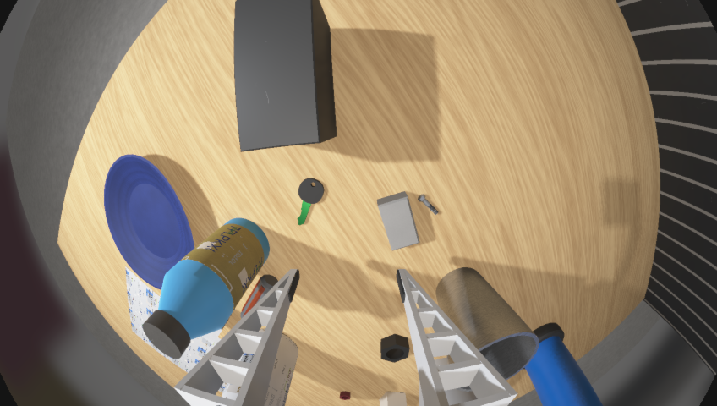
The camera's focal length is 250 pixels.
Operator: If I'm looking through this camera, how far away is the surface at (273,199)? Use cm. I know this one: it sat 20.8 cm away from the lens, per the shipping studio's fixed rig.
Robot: 20.8 cm.
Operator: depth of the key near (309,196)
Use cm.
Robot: 20.3 cm.
